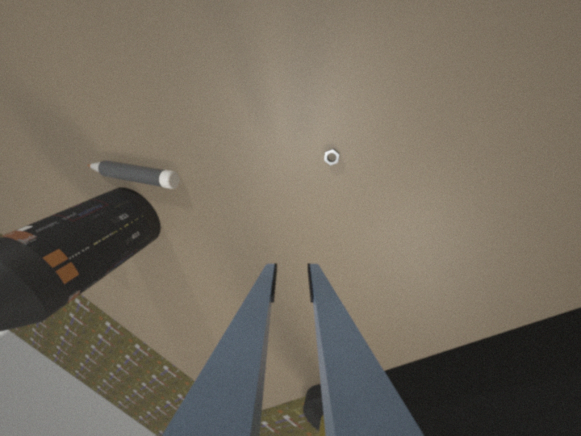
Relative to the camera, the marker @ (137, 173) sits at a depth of 221 mm.
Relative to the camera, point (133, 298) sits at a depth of 349 mm.
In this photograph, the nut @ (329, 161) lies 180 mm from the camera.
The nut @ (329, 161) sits 180 mm from the camera.
